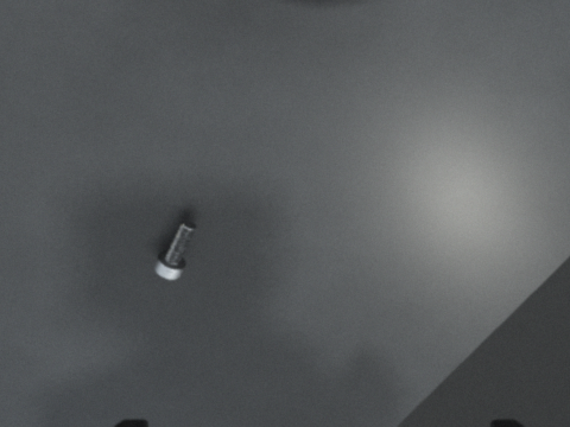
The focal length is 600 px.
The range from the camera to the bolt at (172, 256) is 23.6cm.
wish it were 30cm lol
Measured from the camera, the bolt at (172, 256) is 23.6cm away.
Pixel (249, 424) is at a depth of 30.5cm.
